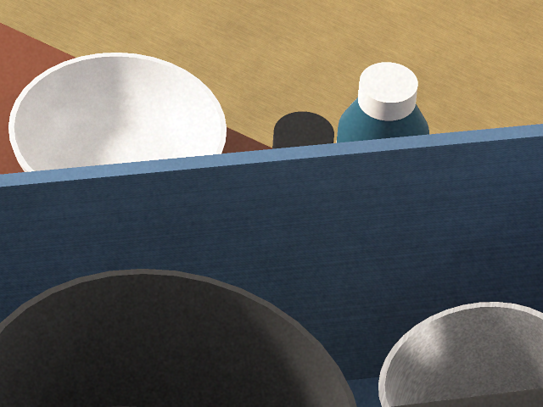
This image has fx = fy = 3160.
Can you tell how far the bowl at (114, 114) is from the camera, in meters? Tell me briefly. Roughly 1.75 meters.
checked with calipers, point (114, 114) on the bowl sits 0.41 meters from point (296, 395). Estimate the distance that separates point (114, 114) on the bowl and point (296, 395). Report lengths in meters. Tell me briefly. You said it's 0.41 meters.
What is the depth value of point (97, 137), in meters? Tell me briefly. The depth is 1.84 meters.
